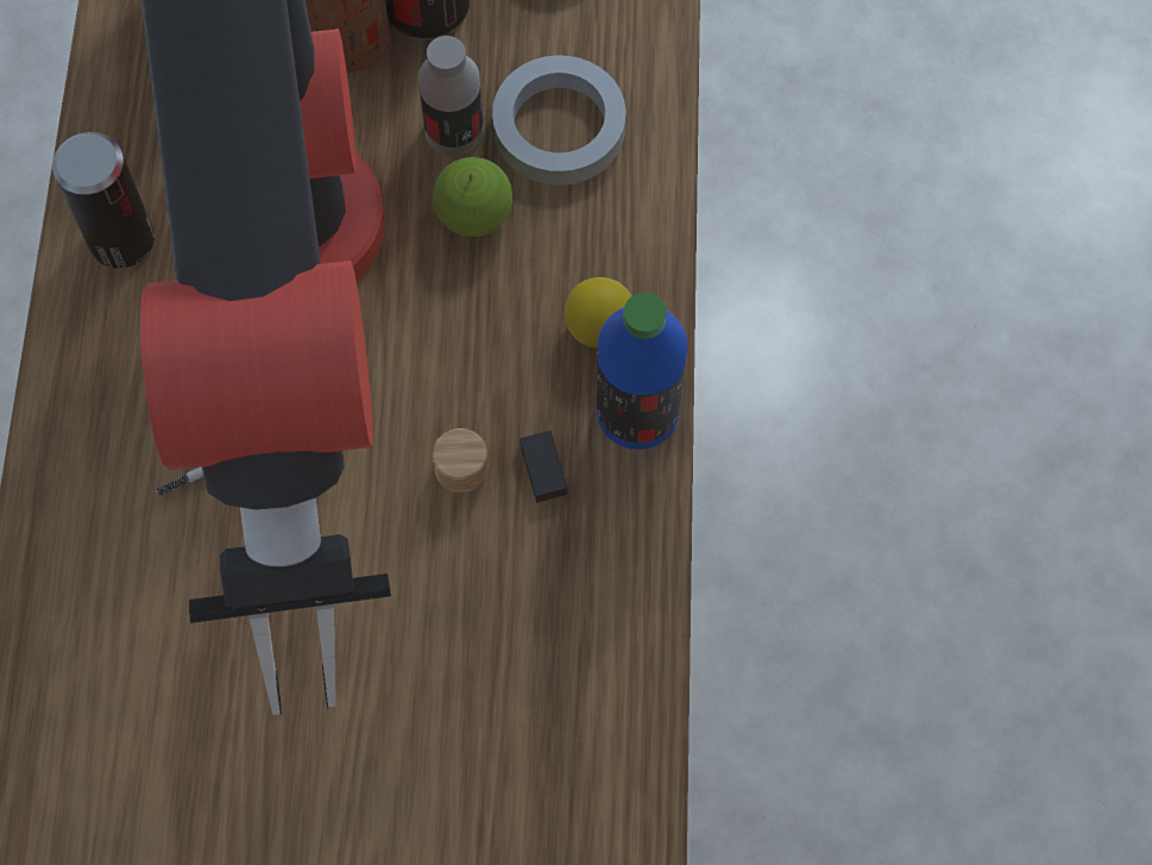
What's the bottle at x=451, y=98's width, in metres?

About 0.05 meters.

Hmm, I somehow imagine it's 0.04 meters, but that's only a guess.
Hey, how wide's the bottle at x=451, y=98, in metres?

0.05 meters

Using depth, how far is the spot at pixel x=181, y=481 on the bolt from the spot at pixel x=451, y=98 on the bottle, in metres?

My estimate is 0.36 meters.

